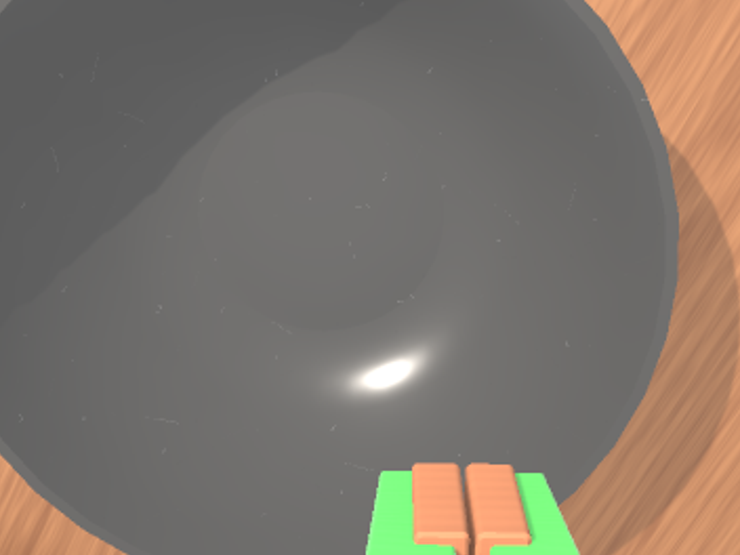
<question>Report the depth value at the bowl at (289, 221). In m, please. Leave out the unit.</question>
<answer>0.254</answer>
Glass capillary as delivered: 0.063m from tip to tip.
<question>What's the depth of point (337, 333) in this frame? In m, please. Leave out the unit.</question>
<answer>0.264</answer>
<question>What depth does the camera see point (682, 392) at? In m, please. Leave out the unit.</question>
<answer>0.27</answer>
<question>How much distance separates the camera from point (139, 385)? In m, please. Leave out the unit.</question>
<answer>0.249</answer>
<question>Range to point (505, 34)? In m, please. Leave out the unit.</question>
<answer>0.21</answer>
